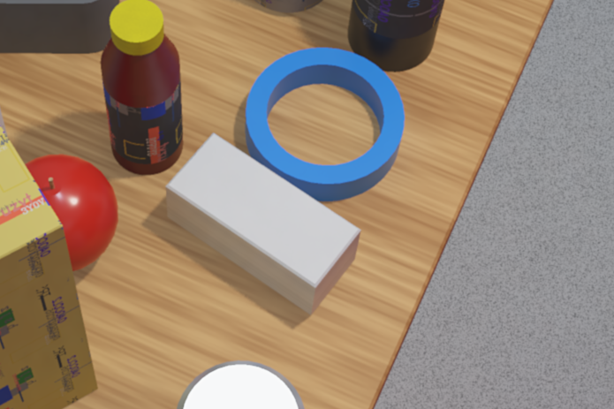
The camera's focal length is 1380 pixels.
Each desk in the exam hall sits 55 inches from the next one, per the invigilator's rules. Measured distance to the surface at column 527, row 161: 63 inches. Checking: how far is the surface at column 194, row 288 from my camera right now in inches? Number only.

28.8

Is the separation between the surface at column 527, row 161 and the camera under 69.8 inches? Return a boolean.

True

